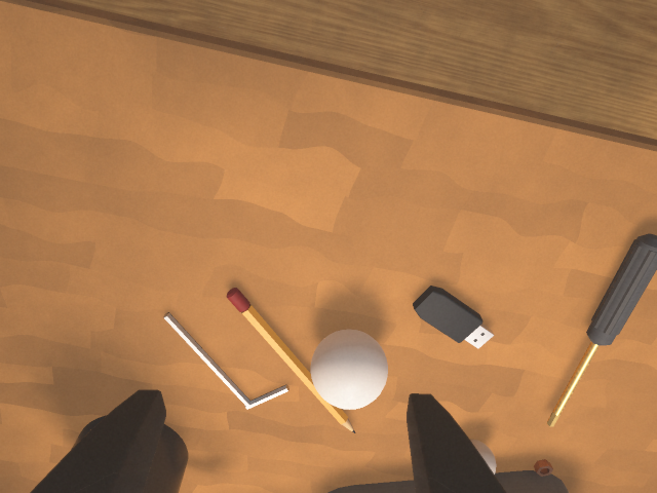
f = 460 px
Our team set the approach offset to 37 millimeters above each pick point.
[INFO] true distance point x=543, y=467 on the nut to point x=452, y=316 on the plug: 145 millimeters
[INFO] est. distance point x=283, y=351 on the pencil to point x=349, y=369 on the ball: 46 millimeters
